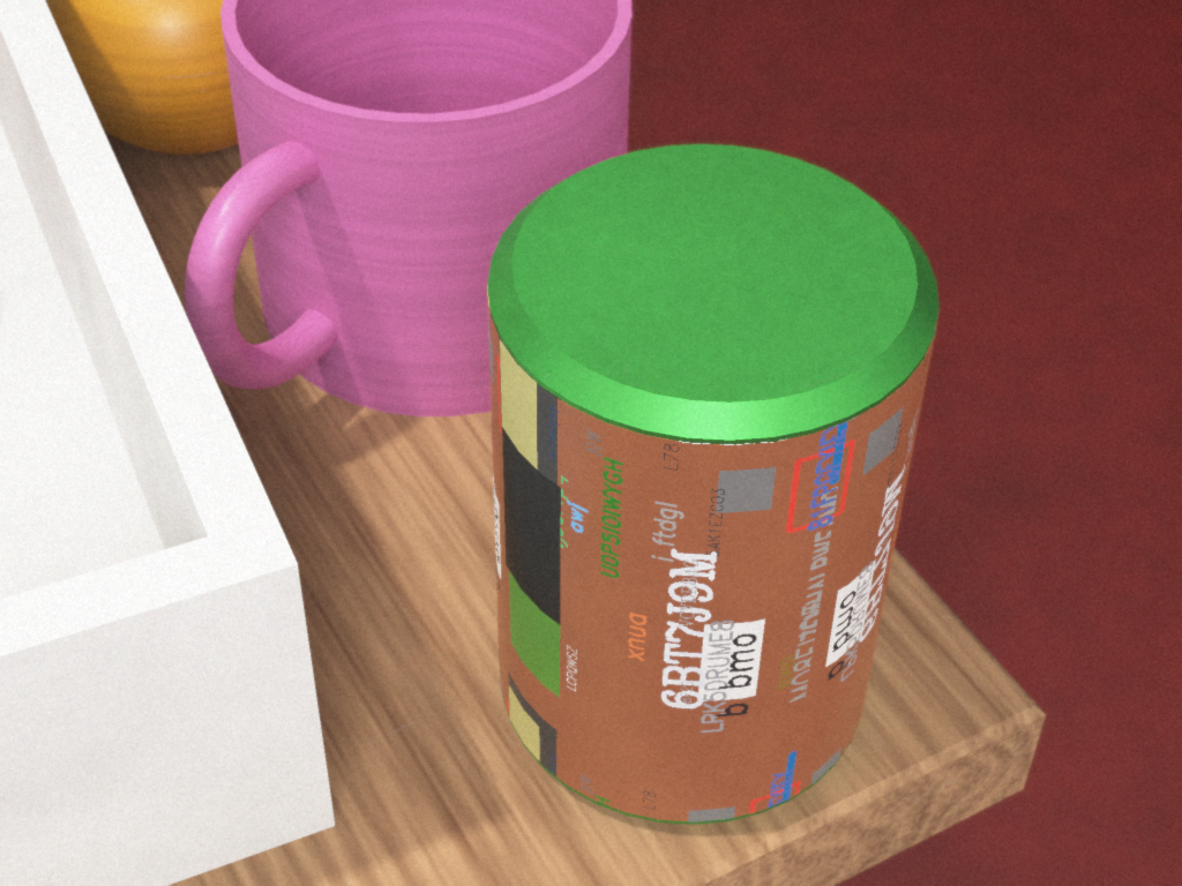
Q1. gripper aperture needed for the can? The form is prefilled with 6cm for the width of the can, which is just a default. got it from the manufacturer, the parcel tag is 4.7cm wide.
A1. 7cm

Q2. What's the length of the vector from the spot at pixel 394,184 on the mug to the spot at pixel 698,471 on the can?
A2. 13cm

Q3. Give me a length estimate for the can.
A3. 13cm

